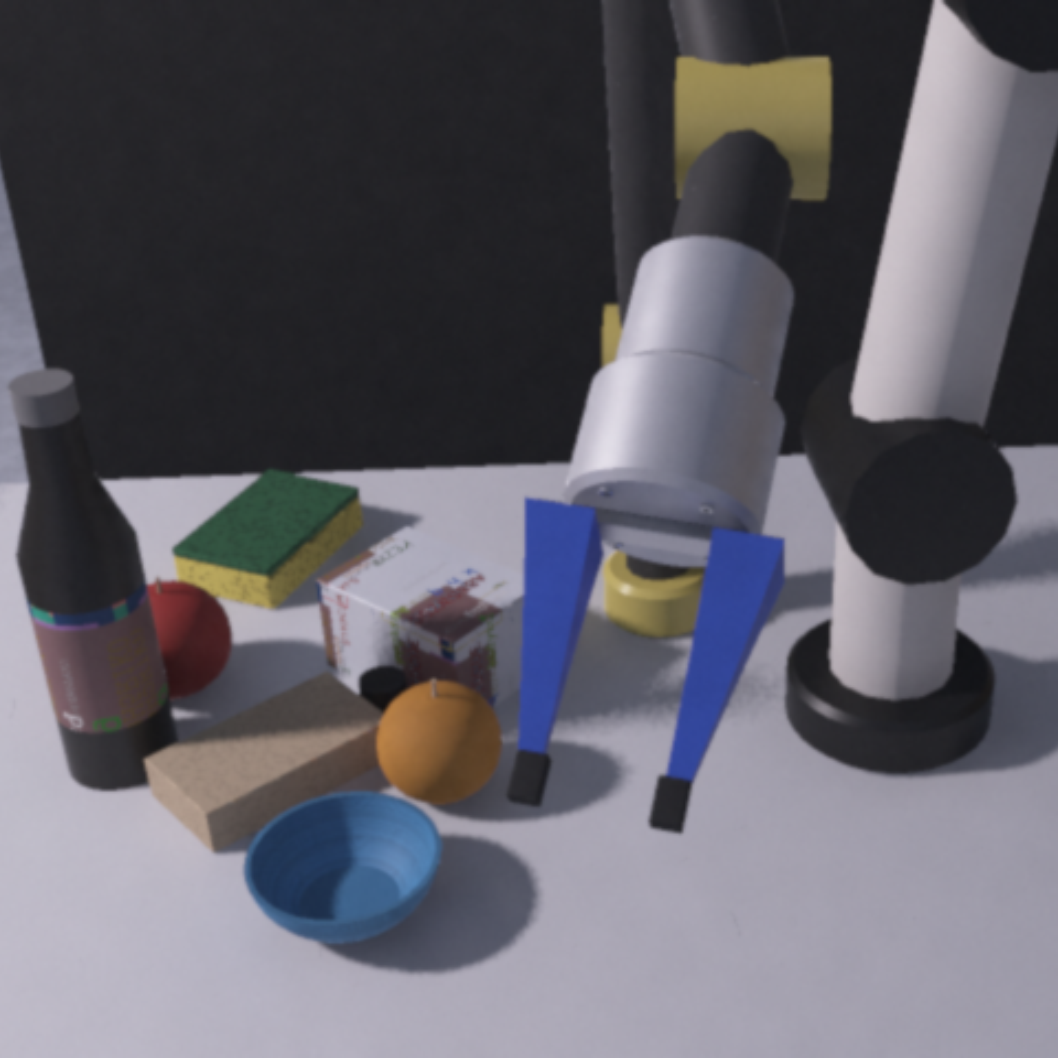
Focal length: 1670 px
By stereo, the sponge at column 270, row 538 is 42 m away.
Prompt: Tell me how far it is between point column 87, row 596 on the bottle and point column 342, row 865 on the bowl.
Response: 7 in

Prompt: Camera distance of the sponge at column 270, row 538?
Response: It looks closer to 42 in, so I'd double-check that 42 m.

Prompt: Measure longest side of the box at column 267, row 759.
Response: 5 in

